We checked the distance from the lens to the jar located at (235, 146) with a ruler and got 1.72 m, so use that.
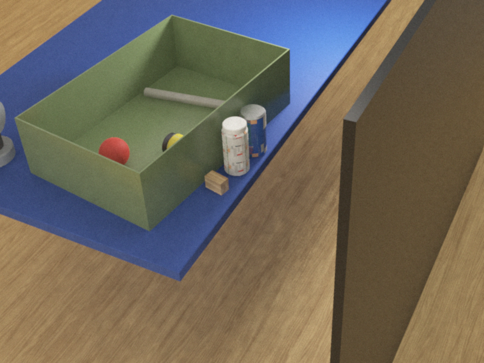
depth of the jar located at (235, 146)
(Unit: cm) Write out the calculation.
Distance from the camera = 172.0 cm (from the question)
No estimate is needed, so the answer is 172.0 cm.
